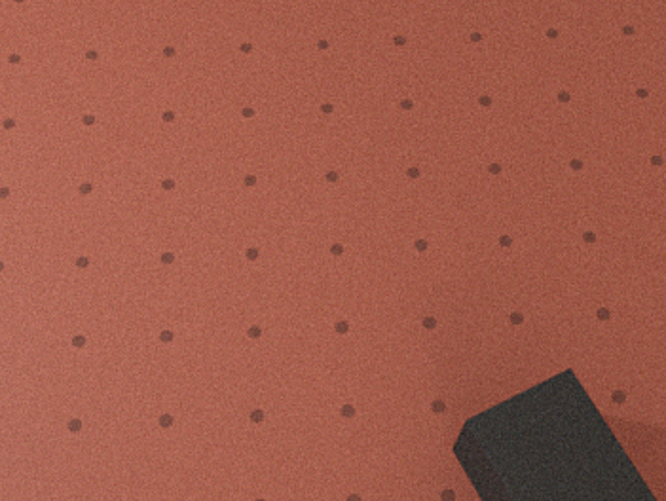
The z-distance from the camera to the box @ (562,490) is 29 cm.
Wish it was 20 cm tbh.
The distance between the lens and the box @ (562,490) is 29 cm.
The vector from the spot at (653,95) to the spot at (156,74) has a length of 20.9 cm.
